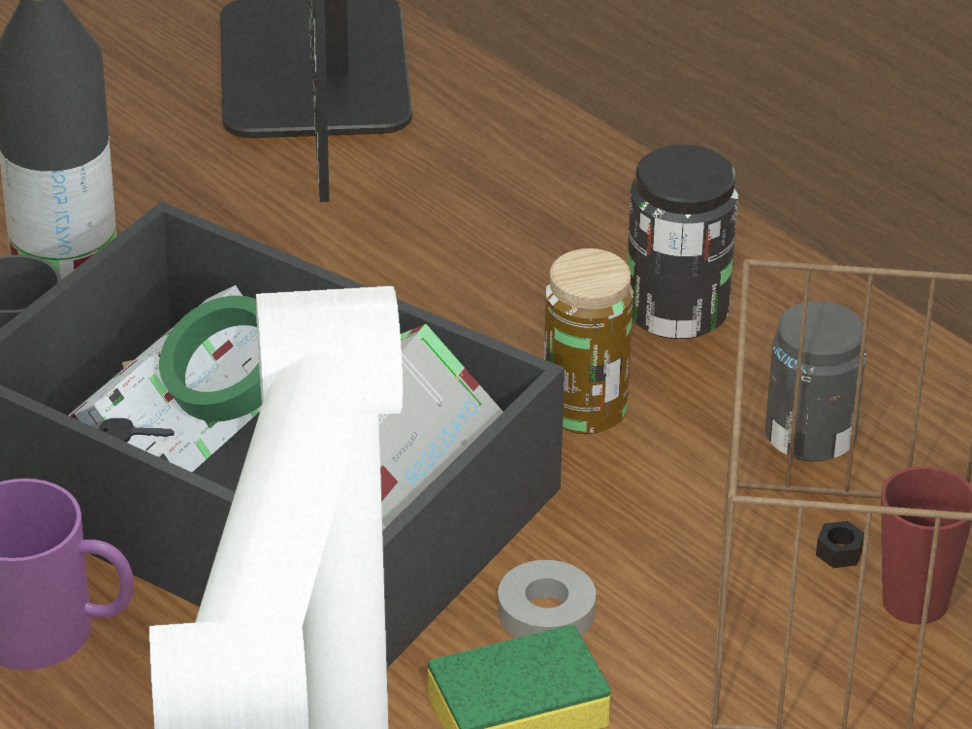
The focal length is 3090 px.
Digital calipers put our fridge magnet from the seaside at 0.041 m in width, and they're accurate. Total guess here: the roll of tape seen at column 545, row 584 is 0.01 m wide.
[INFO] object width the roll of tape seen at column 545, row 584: 0.07 m
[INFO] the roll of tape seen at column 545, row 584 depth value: 2.29 m
